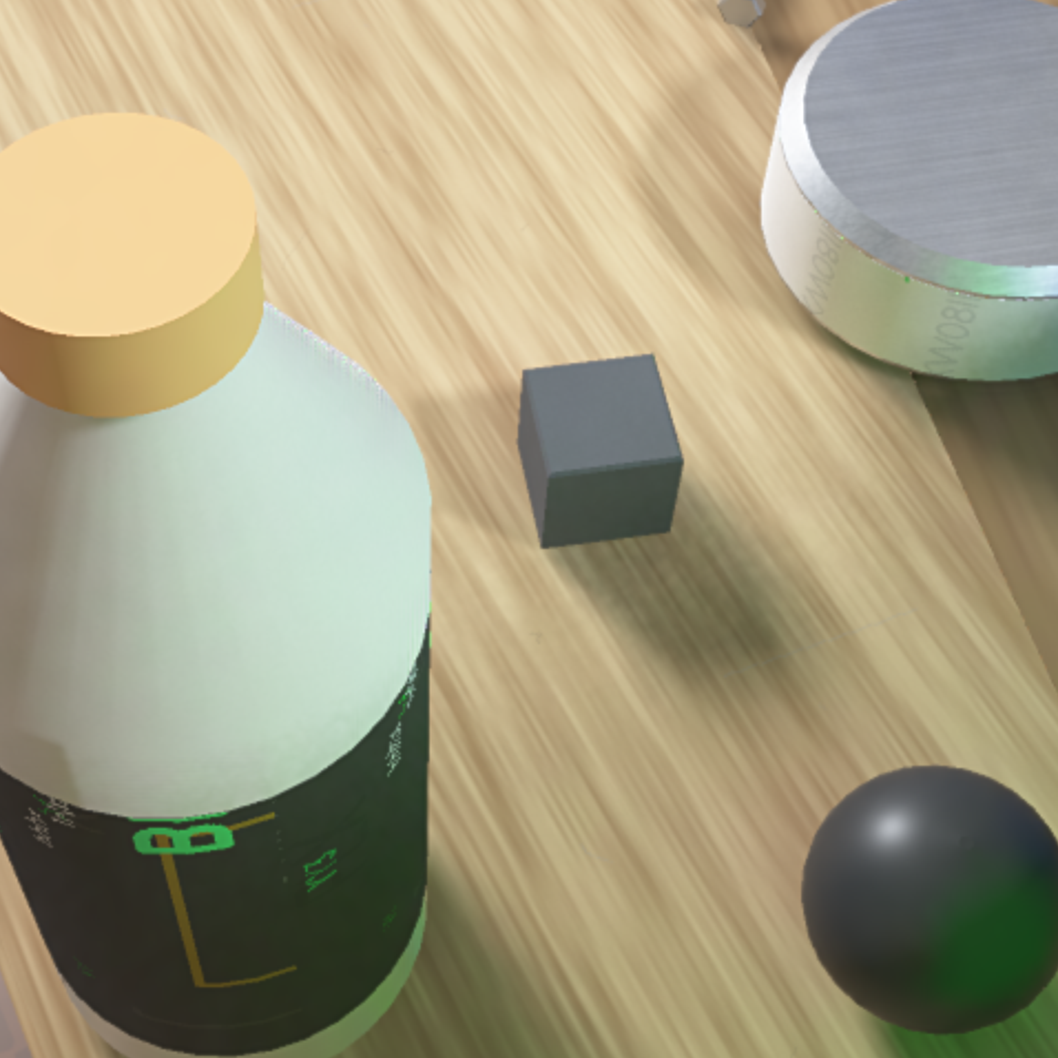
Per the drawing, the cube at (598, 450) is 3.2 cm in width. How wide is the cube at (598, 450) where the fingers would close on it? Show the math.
True size = 3.2 cm (from the question)
No estimate is needed, so the answer is 3.2 cm.
